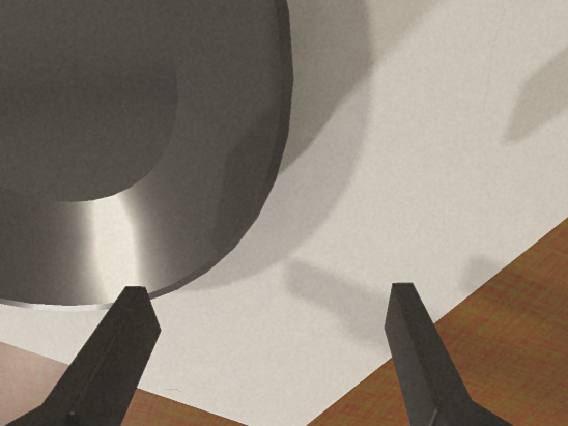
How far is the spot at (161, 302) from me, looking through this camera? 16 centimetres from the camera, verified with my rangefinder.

16 centimetres

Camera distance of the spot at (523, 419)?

20.8 centimetres

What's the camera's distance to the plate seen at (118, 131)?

11.7 centimetres

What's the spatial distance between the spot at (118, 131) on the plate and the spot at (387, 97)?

9.2 centimetres

